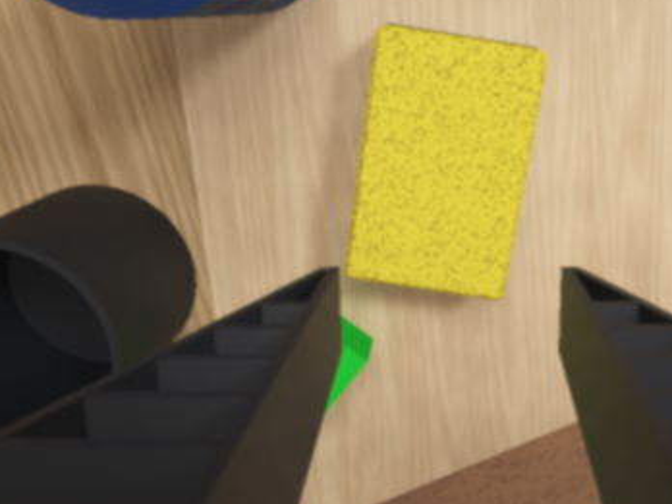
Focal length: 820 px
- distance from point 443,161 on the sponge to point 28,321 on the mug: 19cm.
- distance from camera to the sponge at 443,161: 29cm.
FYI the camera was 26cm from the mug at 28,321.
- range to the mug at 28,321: 26cm.
